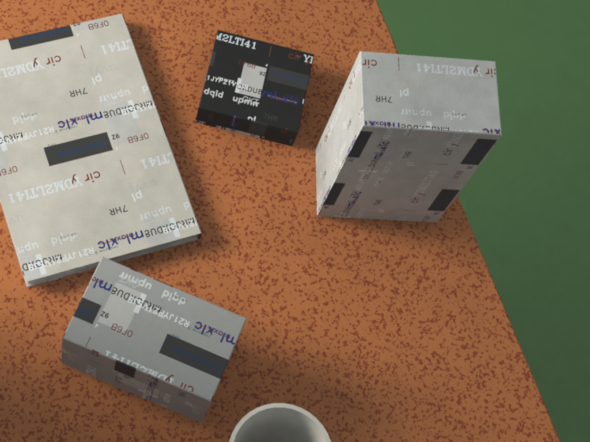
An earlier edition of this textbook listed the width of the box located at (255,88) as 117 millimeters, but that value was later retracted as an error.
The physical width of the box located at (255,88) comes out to 84 millimeters.
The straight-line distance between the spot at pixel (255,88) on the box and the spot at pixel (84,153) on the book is 151 millimeters.
